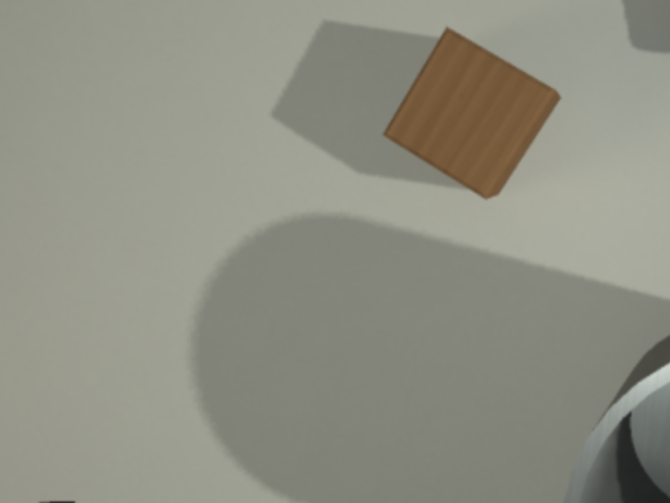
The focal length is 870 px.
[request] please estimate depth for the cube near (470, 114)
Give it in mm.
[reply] about 232 mm
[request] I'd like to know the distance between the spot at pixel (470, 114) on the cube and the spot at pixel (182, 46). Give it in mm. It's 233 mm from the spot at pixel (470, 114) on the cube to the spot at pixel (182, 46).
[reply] 233 mm
